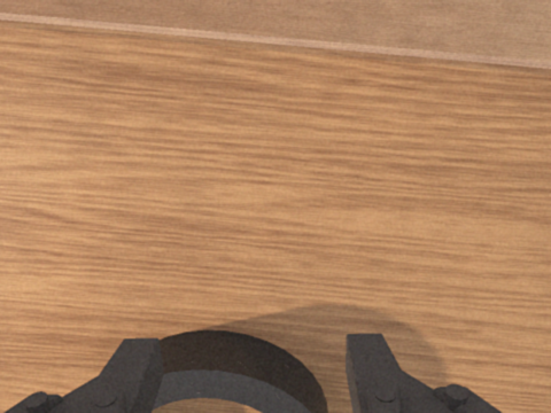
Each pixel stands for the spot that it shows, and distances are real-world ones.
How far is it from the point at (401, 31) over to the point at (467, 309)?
around 959mm
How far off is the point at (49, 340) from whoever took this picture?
around 212mm
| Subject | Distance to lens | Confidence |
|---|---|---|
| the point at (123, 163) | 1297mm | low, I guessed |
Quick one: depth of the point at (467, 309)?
around 198mm
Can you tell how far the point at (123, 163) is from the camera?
around 176mm
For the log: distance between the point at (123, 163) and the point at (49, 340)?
around 95mm
